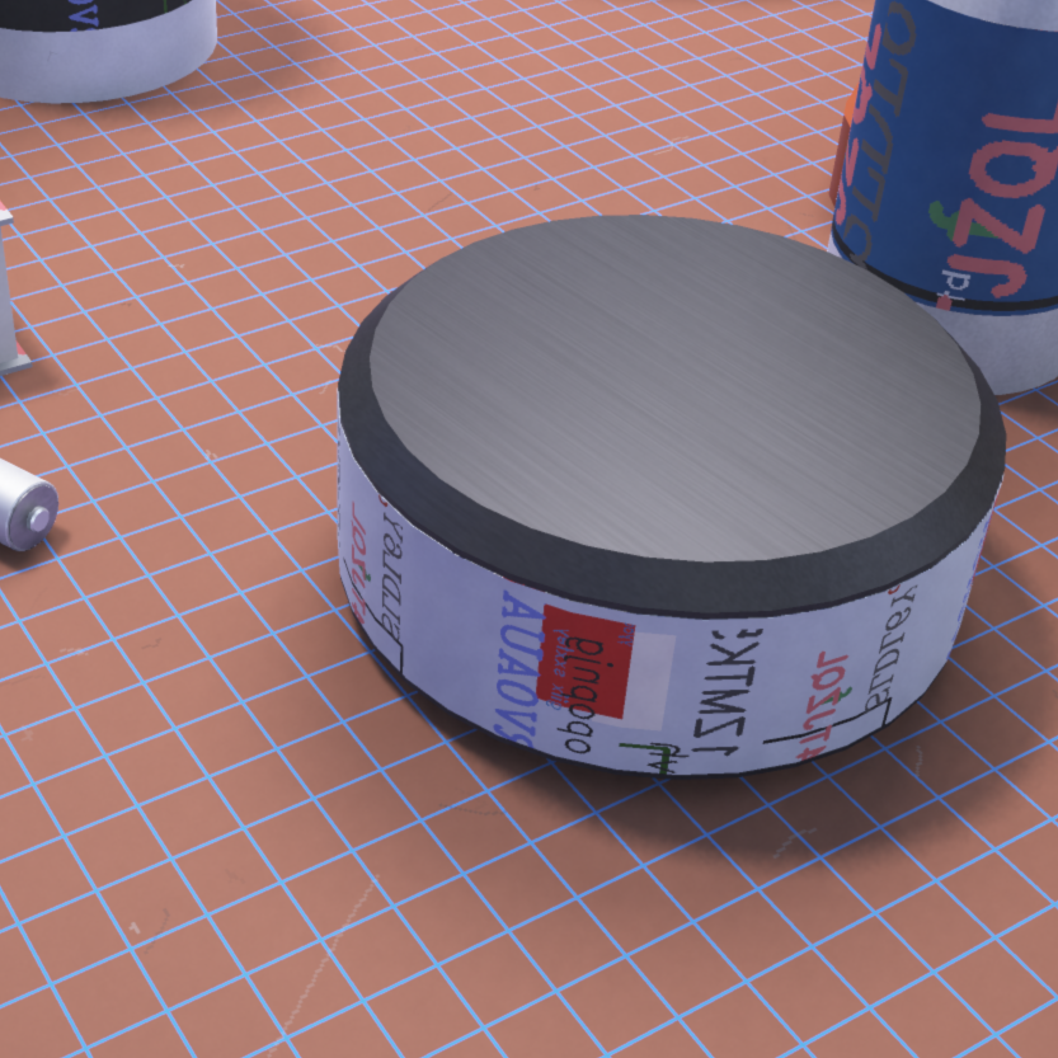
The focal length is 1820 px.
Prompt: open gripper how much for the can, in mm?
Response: 80 millimeters

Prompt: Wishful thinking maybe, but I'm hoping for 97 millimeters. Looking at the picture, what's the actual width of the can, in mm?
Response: 80 millimeters

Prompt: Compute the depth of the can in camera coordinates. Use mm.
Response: 212 millimeters

